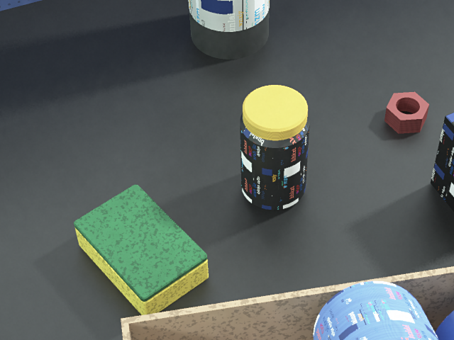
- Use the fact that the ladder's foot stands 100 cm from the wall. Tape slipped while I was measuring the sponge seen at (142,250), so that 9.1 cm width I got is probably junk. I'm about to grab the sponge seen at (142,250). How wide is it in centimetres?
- About 7.5 cm.
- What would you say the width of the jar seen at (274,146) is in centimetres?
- About 6.1 cm.
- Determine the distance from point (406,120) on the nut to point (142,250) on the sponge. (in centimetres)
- About 30.4 cm.
